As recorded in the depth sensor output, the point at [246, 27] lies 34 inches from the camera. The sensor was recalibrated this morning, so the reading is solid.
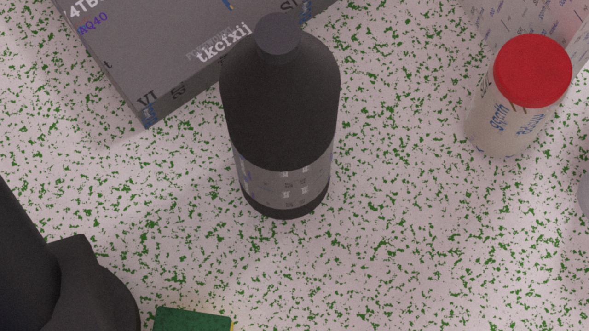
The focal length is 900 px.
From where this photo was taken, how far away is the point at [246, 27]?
34 inches.
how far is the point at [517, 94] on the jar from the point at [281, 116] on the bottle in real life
9 inches.
